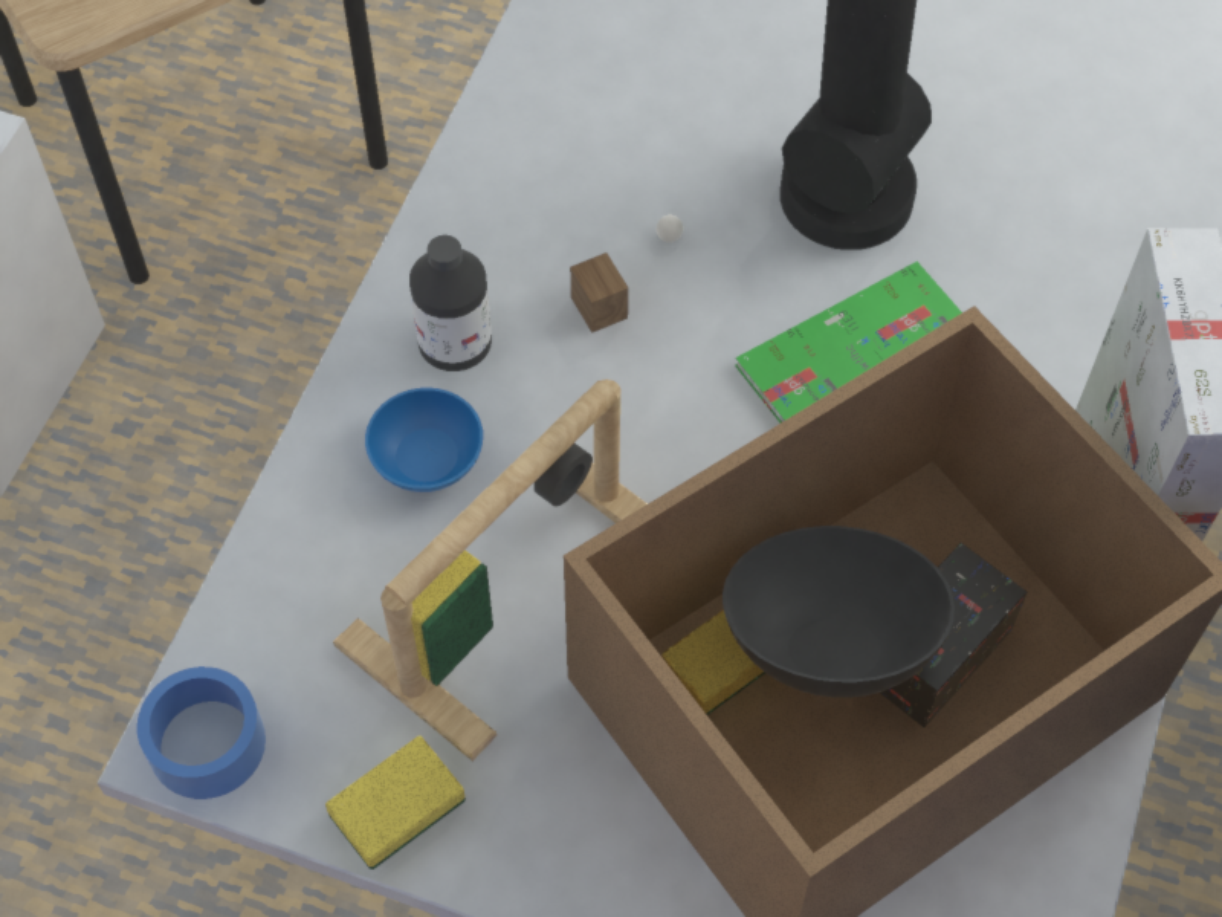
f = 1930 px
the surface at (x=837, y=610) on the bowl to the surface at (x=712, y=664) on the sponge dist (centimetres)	11
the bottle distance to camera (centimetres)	169
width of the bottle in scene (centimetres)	7
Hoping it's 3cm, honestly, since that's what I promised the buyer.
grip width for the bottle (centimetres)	7
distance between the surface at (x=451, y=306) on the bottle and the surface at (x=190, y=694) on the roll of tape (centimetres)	40
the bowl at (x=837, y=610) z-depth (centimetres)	158
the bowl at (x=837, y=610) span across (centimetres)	18
